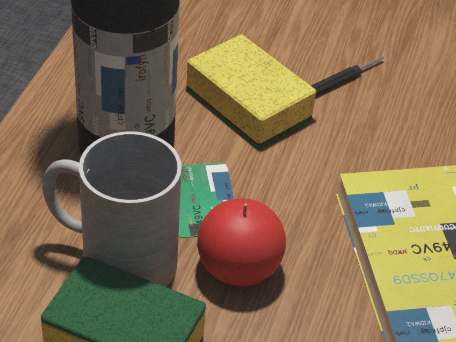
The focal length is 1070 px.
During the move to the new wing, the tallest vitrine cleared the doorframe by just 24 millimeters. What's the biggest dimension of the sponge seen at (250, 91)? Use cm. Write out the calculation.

Distance ≈ 100.1 cm
Edge pixels: (204, 52), (297, 128)
Size in pixels = √((297 - 204)² + (128 - 52)²) = 120 px
Real size = distance · size in pixels / focal length = 100.1 · 120 / 1070 = 11.2 cm
